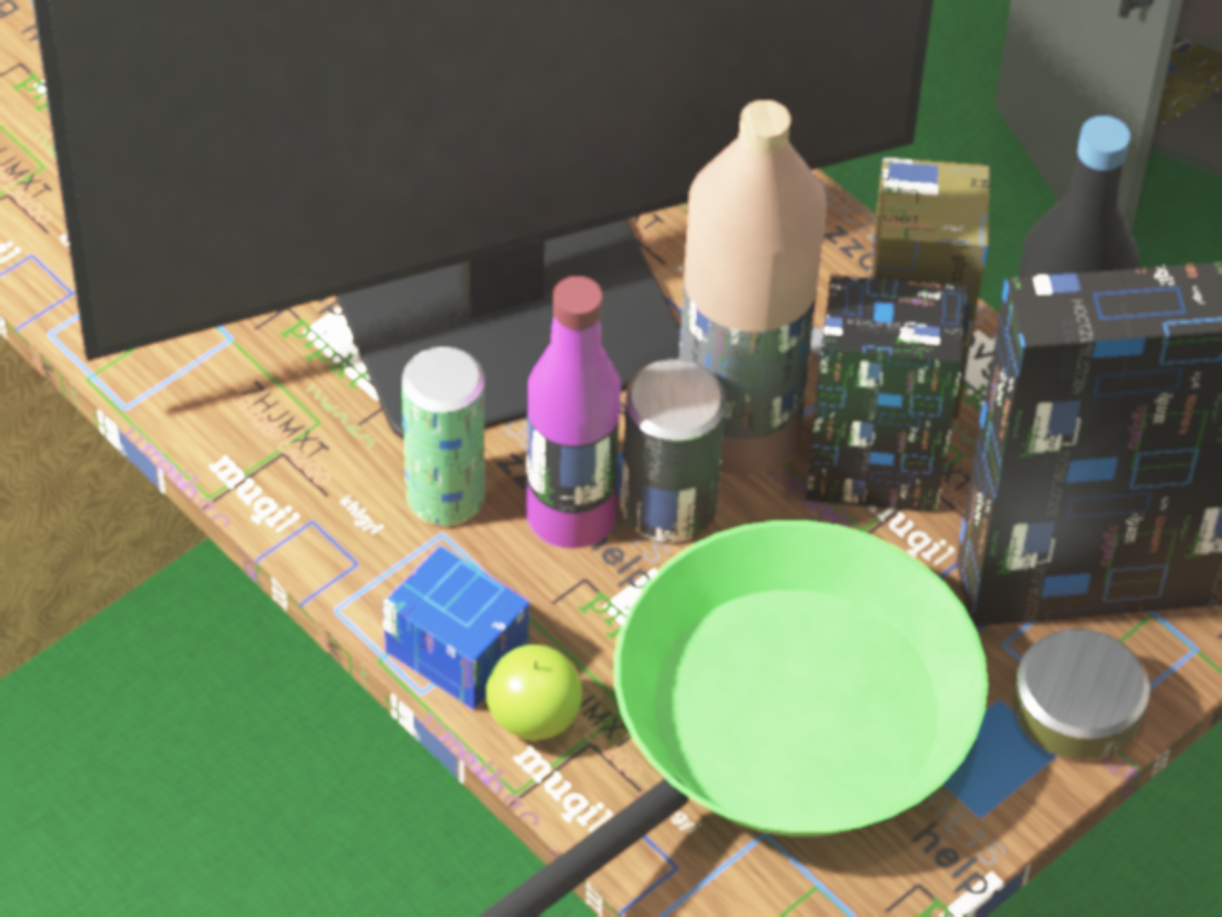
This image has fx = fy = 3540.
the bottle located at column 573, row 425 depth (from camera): 228 centimeters.
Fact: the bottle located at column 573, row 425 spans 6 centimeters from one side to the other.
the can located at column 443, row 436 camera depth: 233 centimeters.
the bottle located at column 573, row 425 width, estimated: 6 centimeters.
